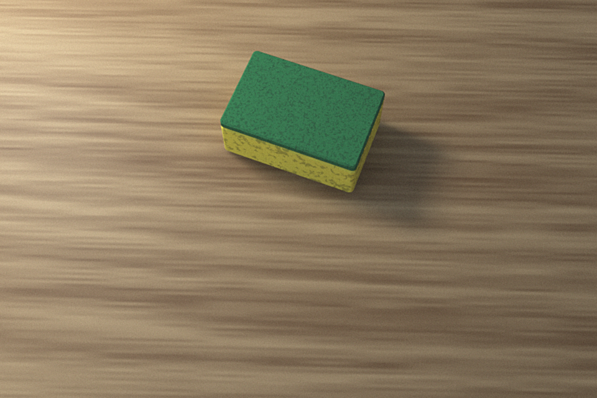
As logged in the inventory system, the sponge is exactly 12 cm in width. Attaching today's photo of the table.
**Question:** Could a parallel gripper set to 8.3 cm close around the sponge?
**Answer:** no

